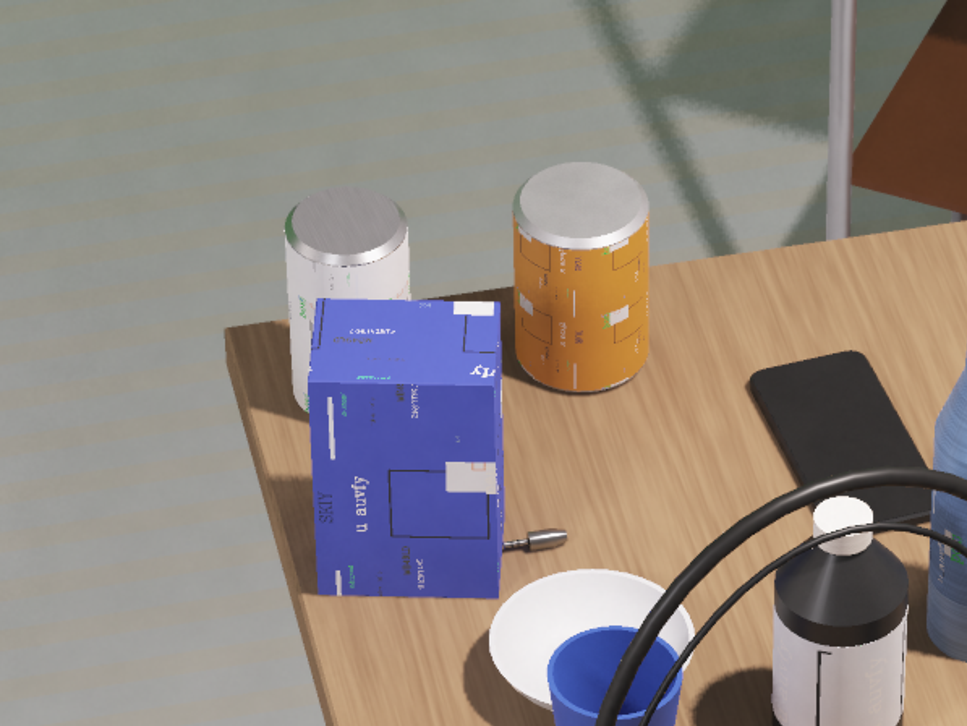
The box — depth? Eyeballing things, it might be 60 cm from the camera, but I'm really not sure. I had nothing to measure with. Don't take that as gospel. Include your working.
Actual span ≈ 9.9 cm
Edge pixels: (311, 448), (502, 448)
Apparent span = 502 - 311 = 191 px
Focal length ≈ 6180 px
Depth = focal length · actual span / apparent span = 6180 · 9.9 / 191 = 320.3 cm
